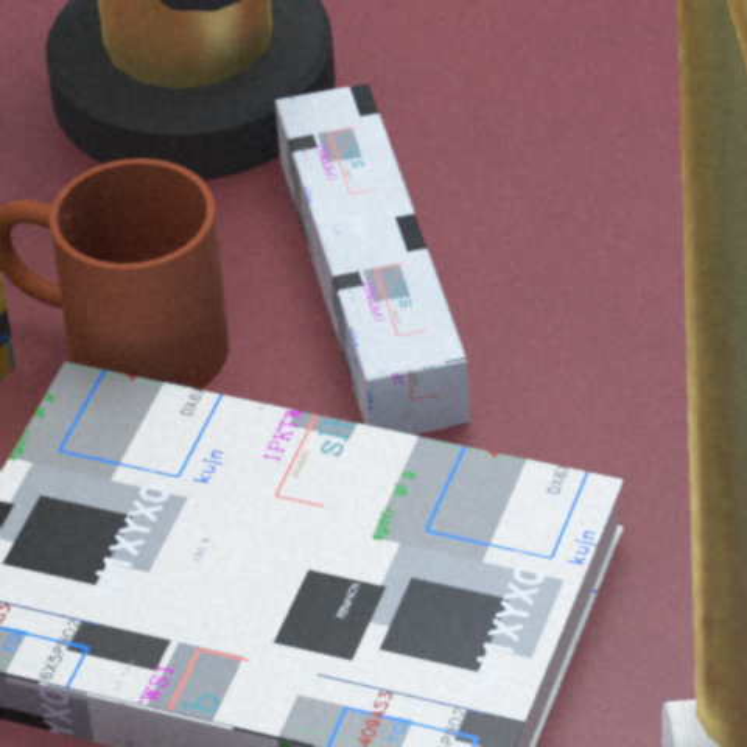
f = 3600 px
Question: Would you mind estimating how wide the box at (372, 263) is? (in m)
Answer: 0.05

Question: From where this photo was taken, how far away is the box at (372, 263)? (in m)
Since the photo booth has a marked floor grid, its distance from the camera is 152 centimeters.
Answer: 1.52

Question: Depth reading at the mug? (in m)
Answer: 1.47

